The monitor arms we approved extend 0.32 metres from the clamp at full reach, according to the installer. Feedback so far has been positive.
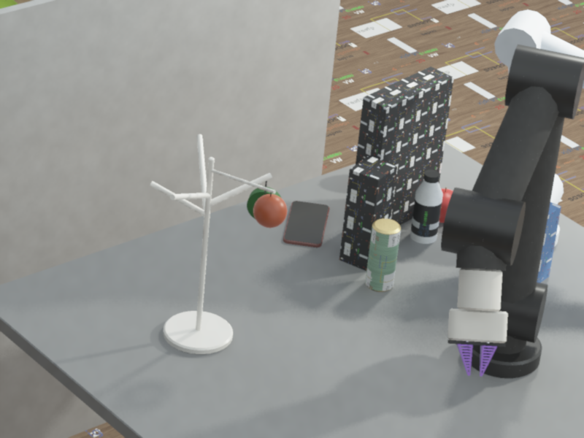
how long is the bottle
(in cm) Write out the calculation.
Depth ≈ 426.1 cm
Opposite edges: (422, 243), (432, 170)
Apparent size = √((432 − 422)² + (243 − 170)²) = 74 px
Focal length ≈ 2200 px
Real size = depth × apparent size ÷ focal length = 426.1 × 74 ÷ 2200 = 14.3 cm
